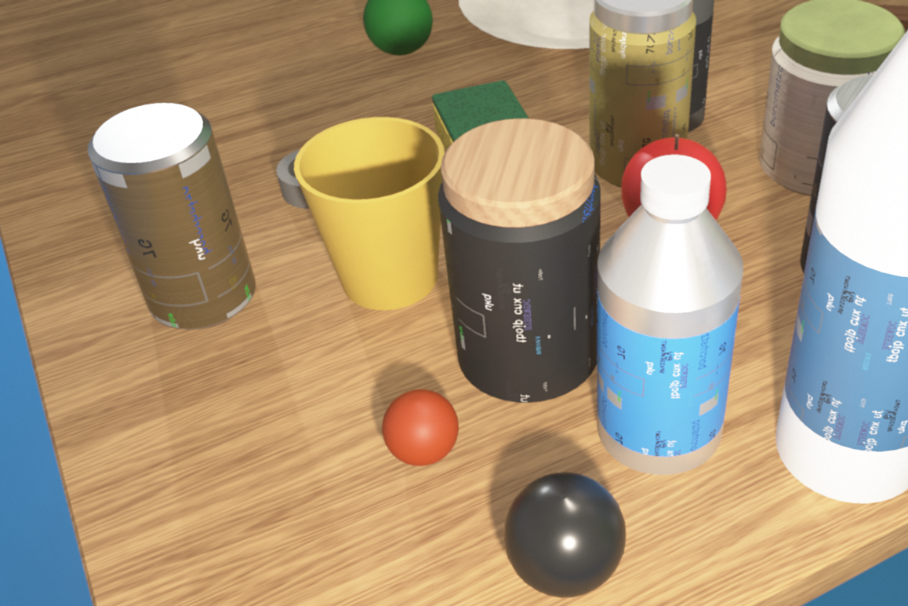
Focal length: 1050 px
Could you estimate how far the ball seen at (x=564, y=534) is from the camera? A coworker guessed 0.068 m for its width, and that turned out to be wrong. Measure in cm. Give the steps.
Real span ~ 5.5 cm
Edge pixels: (506, 515), (622, 554)
Span in pixels = sqrt((622 - 506)**2 + (554 - 515)**2) = 122 px
Distance from the camera = focal length * real span / span in pixels = 1050 * 5.5 / 122 = 47.3 cm
